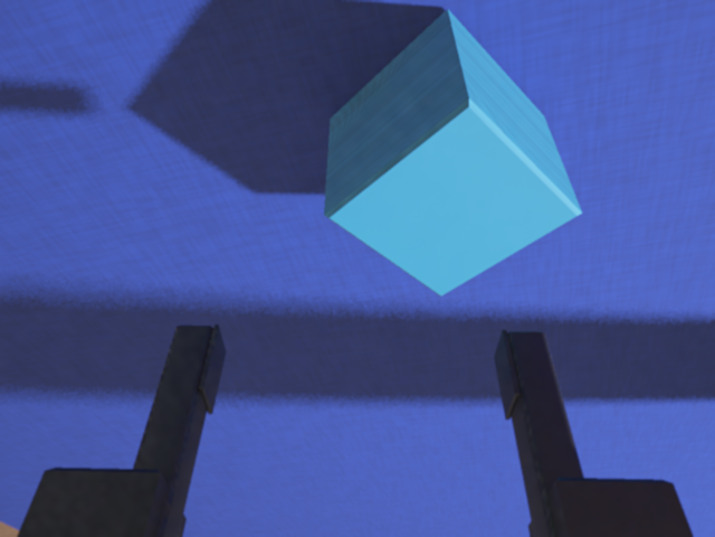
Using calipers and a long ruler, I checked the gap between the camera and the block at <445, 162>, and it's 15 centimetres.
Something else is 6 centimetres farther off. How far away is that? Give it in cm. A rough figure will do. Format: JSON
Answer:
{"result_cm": 21}
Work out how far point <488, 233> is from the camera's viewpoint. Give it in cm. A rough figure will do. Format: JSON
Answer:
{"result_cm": 17}
